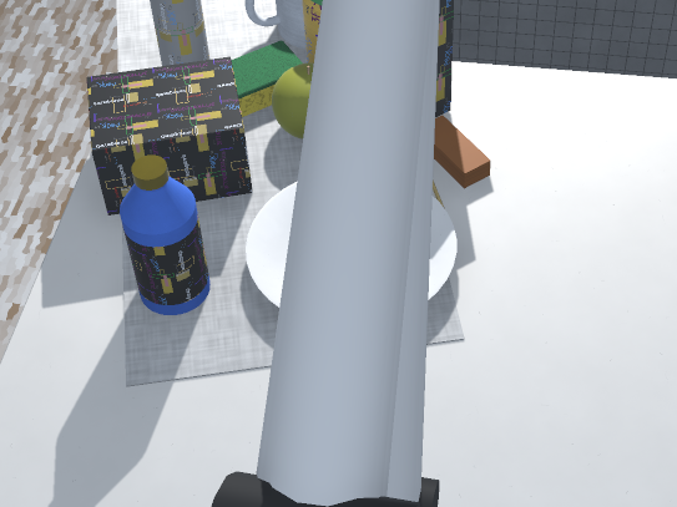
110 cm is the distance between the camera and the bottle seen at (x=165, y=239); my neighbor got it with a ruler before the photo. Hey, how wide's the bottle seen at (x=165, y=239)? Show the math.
Distance from the camera = 110.0 cm (as stated)
Edges: (127, 243), (199, 225)
Size in pixels = sqrt((199 - 127)^2 + (243 - 225)^2) = 74 px
Focal length: about 1260 px
Actual size = distance from the camera * size in pixels / focal length = 110.0 * 74 / 1260 = 6.5 cm
